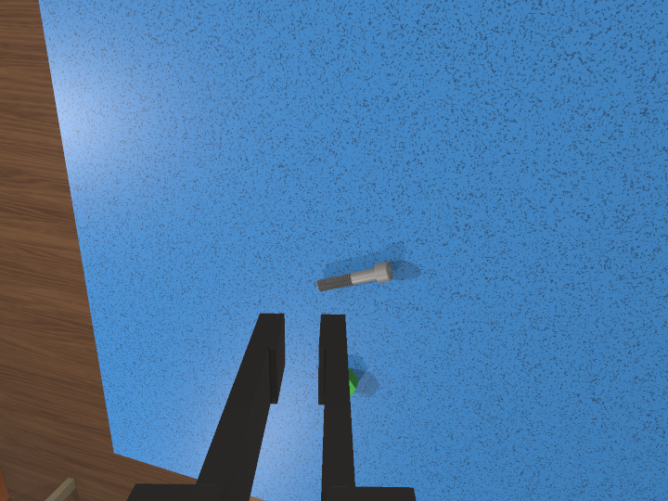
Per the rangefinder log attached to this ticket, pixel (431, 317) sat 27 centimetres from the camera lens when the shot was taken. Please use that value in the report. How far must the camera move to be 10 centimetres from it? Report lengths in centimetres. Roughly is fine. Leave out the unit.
17
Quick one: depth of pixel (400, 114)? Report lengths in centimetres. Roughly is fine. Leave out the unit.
23
